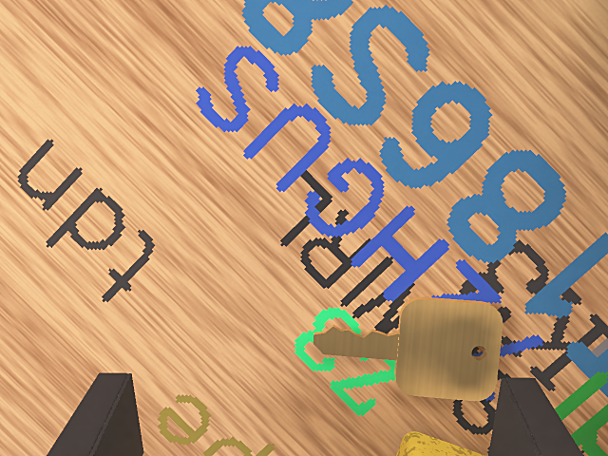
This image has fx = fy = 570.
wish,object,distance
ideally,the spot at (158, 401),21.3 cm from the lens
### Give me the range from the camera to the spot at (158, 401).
Around 16.3 cm.

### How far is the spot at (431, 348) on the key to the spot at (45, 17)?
Around 13.6 cm.

